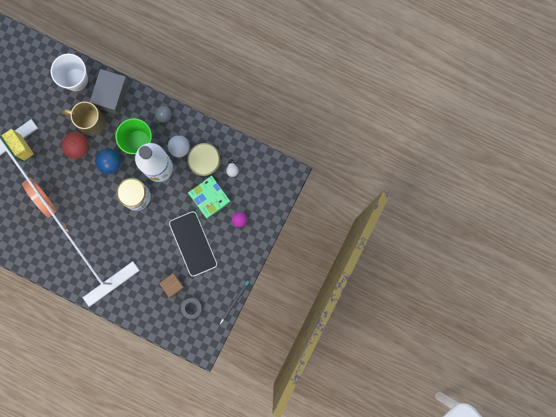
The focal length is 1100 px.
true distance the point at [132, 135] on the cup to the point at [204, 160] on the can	0.2 metres
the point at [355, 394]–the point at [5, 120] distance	1.5 metres
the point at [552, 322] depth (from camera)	3.7 metres
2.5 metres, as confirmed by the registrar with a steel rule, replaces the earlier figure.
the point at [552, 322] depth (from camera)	2.5 metres
